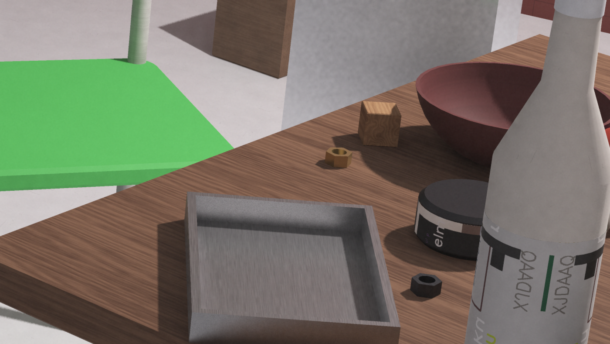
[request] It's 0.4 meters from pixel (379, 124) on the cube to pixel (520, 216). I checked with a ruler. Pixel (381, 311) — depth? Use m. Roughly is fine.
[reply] Approx. 1.2 meters.
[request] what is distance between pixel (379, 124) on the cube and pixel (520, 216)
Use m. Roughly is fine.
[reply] 0.4 meters.
